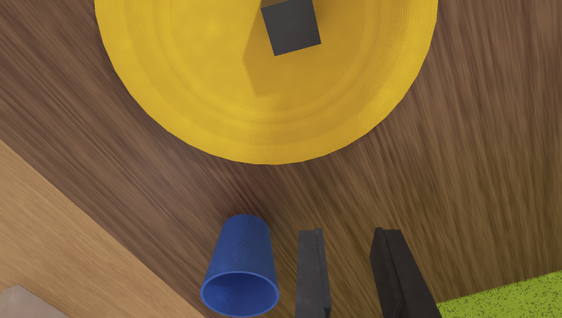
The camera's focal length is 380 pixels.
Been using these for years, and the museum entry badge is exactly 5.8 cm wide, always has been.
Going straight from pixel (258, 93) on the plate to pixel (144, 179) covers 16.9 cm.
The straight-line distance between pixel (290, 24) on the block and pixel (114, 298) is 179.8 cm.
